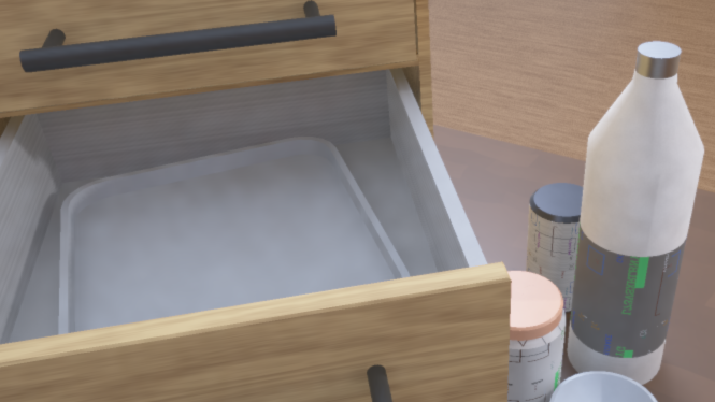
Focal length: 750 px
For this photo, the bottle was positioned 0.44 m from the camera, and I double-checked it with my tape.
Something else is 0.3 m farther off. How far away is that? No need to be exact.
Going by the figure you gave, it's 0.74 m.

